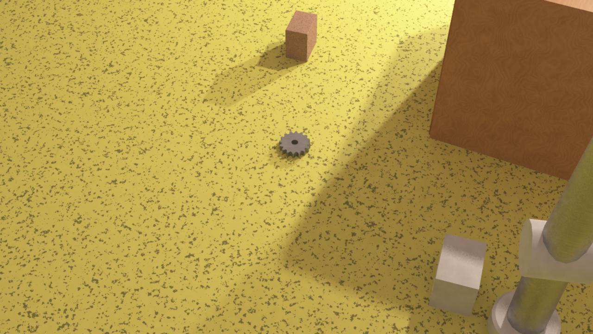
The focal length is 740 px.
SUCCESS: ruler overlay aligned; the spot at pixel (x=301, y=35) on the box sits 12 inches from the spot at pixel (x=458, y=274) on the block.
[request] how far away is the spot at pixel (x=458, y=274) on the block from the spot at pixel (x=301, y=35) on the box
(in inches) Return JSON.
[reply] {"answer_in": 12}
